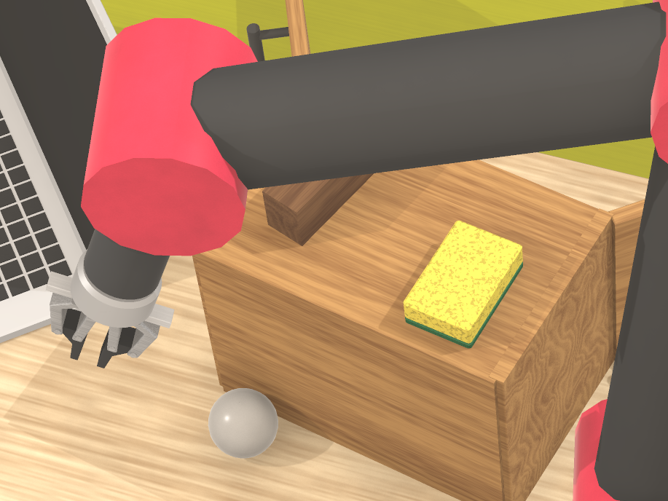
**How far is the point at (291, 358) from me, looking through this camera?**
2.28 meters

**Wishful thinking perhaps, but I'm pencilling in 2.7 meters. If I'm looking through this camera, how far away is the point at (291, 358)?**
2.28 meters

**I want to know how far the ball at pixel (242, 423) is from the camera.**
2.31 meters

